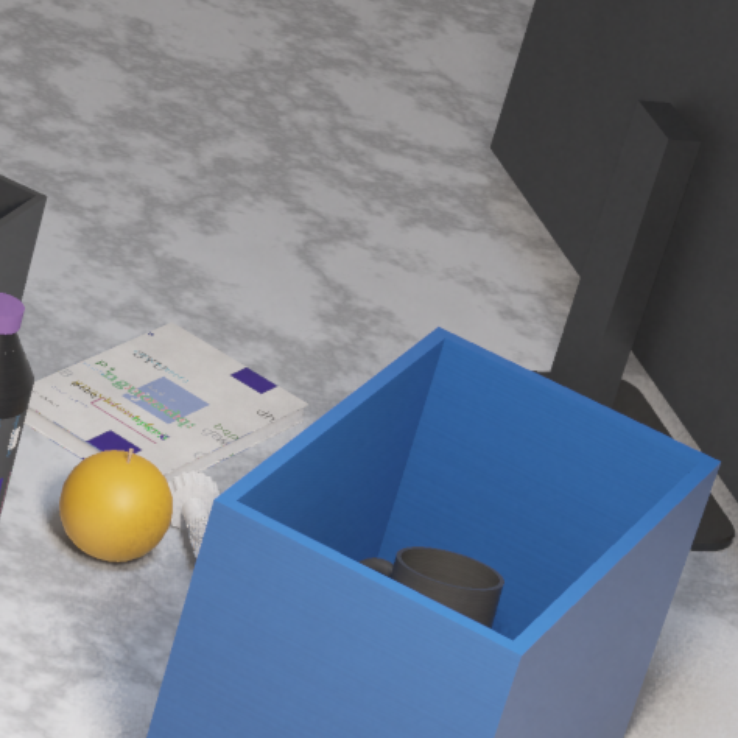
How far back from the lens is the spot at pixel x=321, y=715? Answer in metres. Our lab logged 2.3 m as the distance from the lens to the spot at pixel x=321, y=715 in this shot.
That's given as 2.3 m.
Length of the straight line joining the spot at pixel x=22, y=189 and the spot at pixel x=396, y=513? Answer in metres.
I get 0.39 m.
